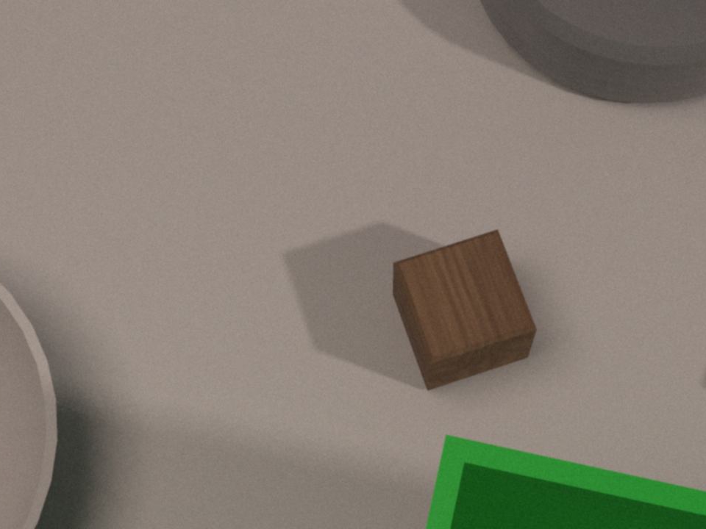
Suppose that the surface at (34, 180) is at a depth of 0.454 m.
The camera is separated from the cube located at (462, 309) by 0.408 m.
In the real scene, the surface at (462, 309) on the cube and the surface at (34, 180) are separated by 0.132 m, point to point.
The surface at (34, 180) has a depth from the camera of 0.454 m.
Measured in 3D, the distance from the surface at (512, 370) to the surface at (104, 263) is 0.117 m.
